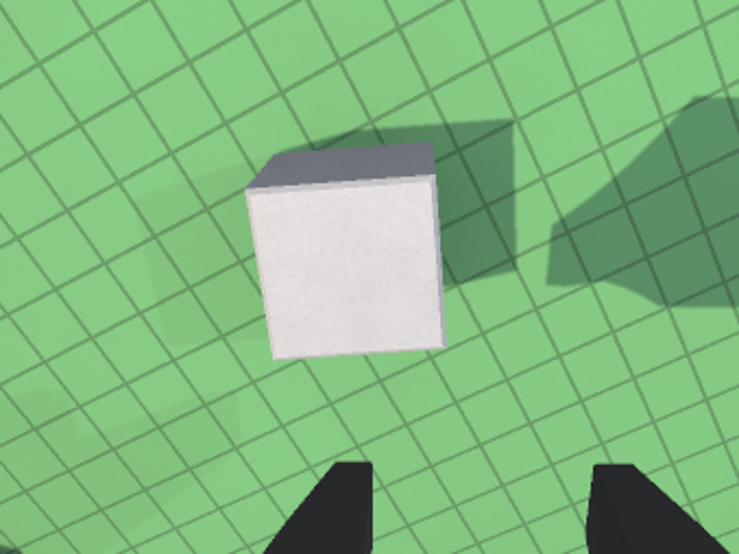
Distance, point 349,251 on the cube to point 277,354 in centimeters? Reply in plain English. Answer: Just about 2.4 centimeters.
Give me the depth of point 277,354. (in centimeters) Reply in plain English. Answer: About 14.1 centimeters.
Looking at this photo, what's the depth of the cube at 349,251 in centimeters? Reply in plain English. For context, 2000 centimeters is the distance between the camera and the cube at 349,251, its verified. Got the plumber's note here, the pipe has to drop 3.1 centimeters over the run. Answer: I think there's been a mix-up: it looks like 13.4 centimeters, not 2000 centimeters.
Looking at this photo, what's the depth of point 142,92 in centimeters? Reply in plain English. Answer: It's 15.9 centimeters away.
